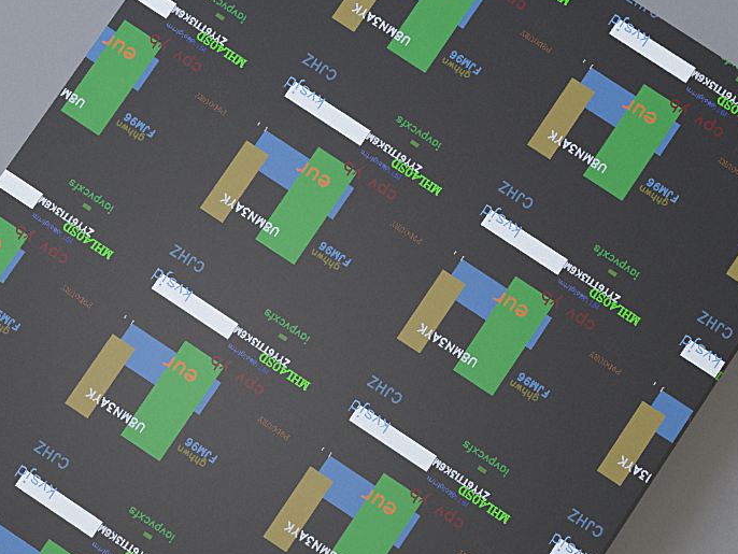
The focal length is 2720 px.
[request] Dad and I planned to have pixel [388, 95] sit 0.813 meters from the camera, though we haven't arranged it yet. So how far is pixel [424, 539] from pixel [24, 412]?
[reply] 0.097 meters.
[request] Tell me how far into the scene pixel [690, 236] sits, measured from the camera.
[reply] 0.64 meters.
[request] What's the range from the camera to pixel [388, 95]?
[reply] 0.645 meters.
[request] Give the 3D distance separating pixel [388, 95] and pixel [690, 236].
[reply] 0.078 meters.
